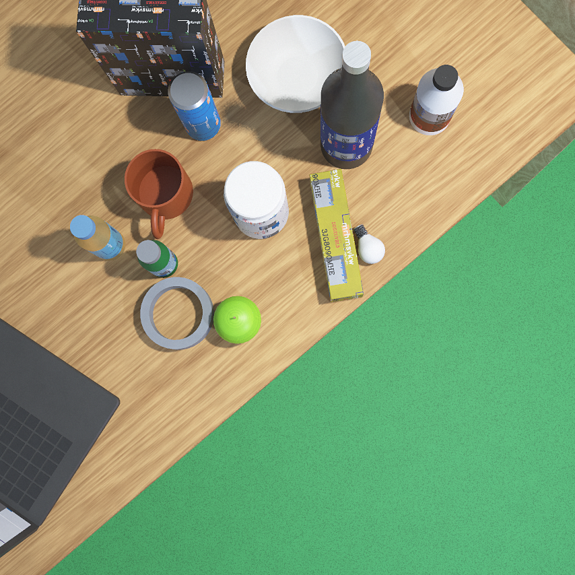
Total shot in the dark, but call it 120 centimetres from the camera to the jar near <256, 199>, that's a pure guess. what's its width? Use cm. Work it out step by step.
Depth ≈ 95.1 cm
Endpoints: (230, 213), (284, 186)
Apparent size = √((284 - 230)² + (213 - 186)²) = 60 px
Focal length ≈ 750 px
Real size = depth · apparent size / focal length = 95.1 · 60 / 750 = 7.6 cm
